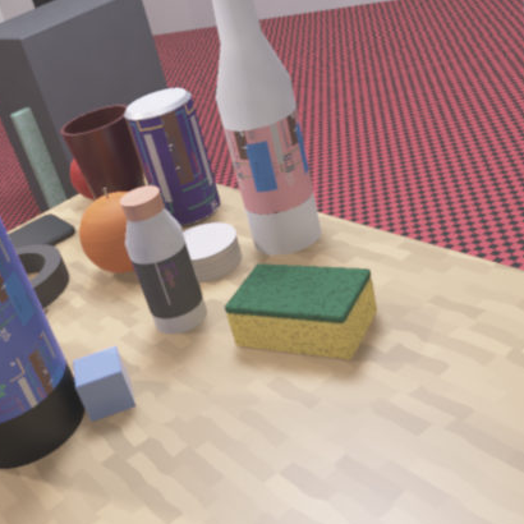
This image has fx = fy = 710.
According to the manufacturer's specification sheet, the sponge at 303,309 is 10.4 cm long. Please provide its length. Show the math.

Physical span ≈ 10.4 cm (given)
Answer: 10.4 cm
